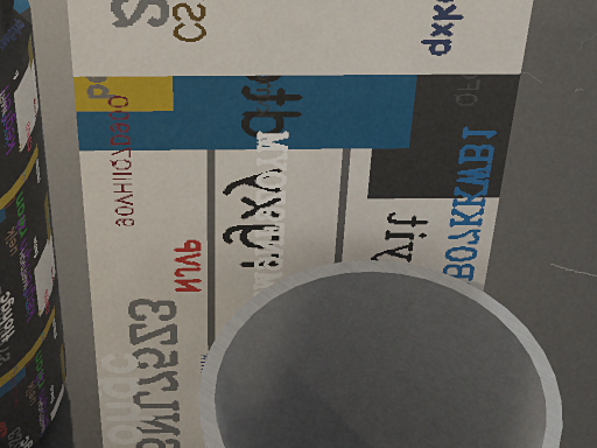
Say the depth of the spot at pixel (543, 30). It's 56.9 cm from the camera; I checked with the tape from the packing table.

56.9 cm

